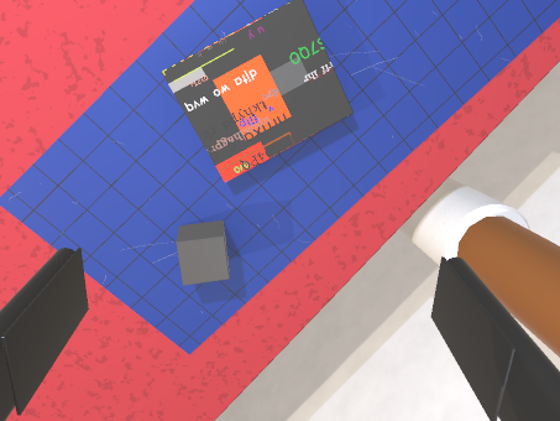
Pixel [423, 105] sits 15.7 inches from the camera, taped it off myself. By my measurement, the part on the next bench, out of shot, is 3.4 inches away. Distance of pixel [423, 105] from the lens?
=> 15.7 inches
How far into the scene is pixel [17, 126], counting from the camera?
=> 13.8 inches
